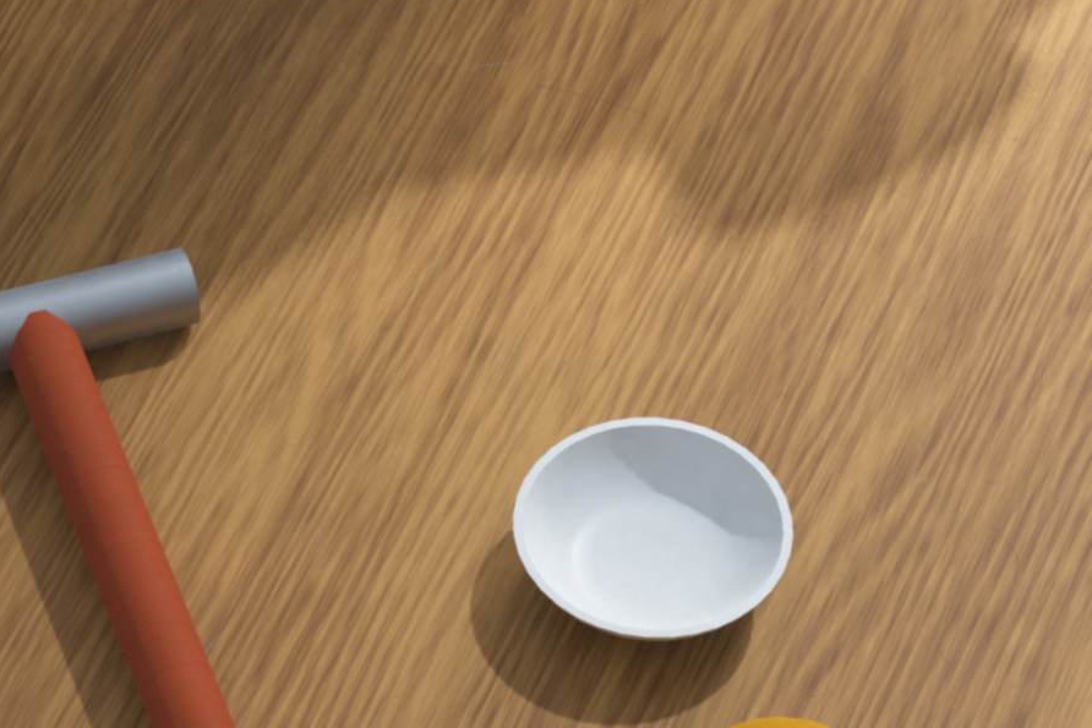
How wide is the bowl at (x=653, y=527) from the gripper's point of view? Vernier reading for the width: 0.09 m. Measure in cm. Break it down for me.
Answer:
True span = 9.0 cm (your figure)
No estimate is needed, so the answer is 9.0 cm.
